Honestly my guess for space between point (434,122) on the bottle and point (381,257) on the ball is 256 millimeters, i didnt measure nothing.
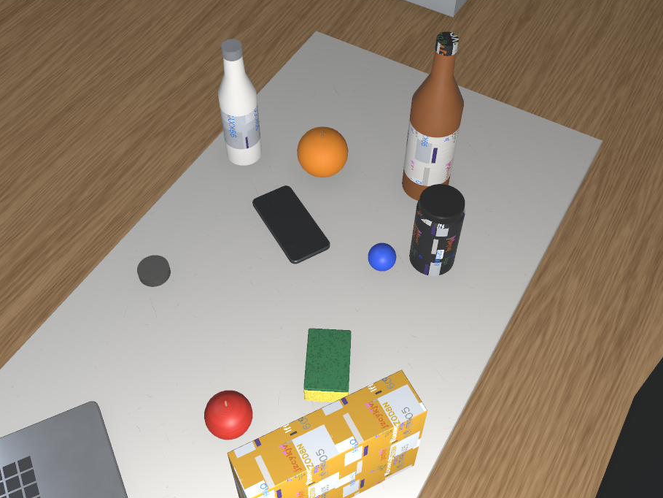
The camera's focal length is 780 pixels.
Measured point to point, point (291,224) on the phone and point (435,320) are 272 millimeters apart.
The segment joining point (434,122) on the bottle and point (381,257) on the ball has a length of 211 millimeters.
